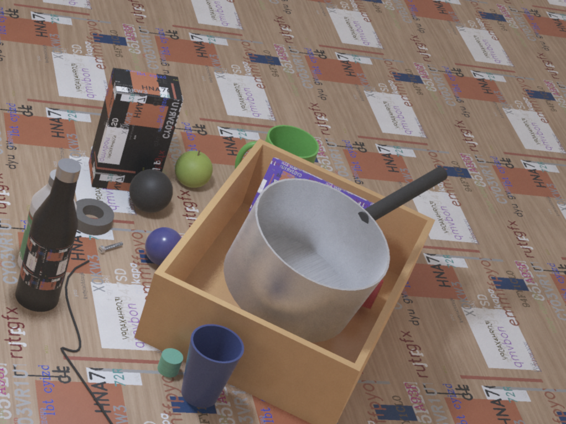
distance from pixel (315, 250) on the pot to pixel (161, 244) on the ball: 0.7 feet
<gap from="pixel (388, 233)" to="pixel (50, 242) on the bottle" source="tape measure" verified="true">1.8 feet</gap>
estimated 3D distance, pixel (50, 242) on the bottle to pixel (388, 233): 1.8 feet
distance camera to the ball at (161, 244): 6.3 feet
